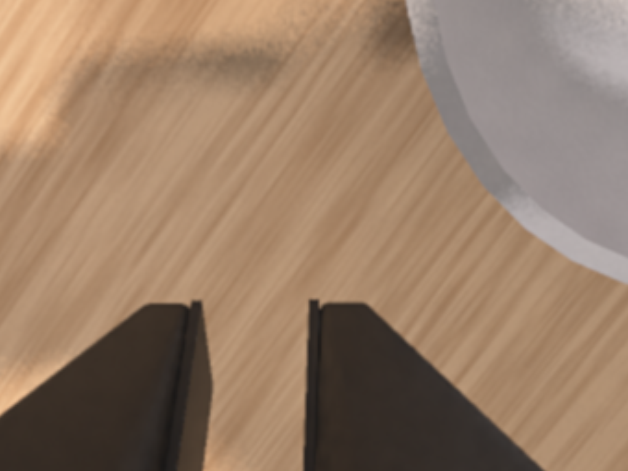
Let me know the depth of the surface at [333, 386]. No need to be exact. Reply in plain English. The depth is 0.09 metres.
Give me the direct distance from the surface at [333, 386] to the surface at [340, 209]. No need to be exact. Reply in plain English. Estimated: 0.05 metres.
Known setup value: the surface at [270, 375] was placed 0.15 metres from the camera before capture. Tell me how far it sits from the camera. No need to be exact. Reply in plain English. Using the given value, 0.15 metres.
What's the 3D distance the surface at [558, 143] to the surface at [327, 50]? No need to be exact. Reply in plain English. 0.03 metres
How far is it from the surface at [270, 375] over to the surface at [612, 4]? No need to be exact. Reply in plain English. Straight line: 0.07 metres.
